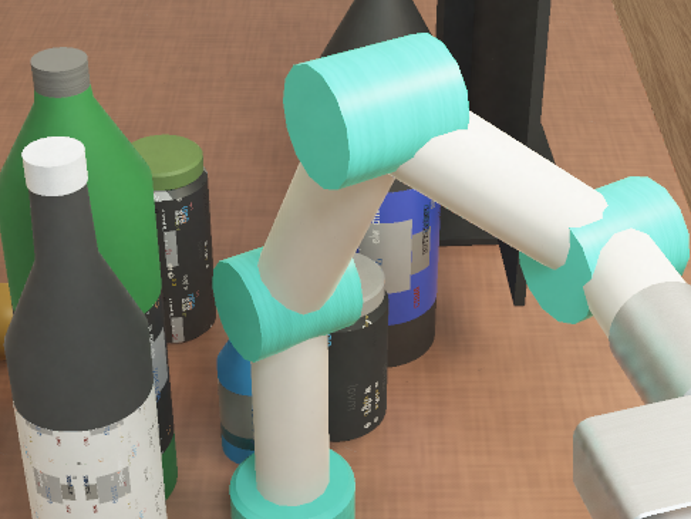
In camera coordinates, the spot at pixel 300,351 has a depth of 78.8cm.
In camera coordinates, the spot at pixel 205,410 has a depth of 98.3cm.
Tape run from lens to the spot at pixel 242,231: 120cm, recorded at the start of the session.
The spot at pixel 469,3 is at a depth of 113.7cm.
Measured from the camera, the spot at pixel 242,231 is 120cm away.
